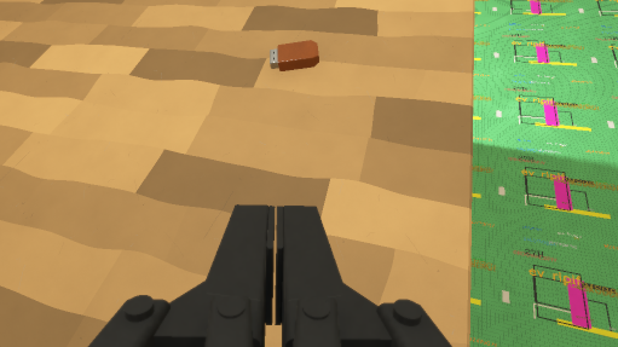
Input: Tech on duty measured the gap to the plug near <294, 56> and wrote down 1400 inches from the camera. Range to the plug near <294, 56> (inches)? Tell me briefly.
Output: 1400 inches can't be right. It looks like about 13.3 inches.
